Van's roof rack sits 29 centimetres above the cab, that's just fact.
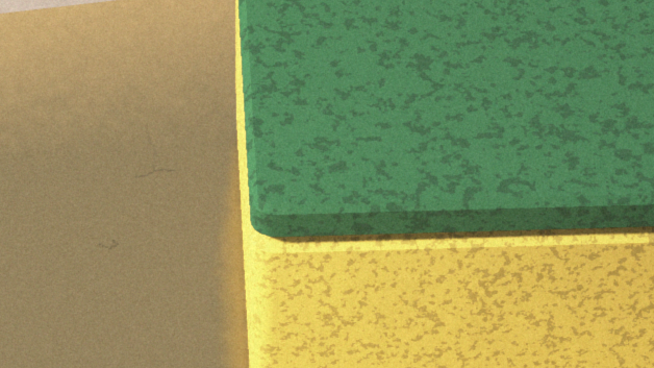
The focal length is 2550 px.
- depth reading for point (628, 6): 37.4 centimetres
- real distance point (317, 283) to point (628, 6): 6.5 centimetres
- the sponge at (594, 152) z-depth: 34.9 centimetres
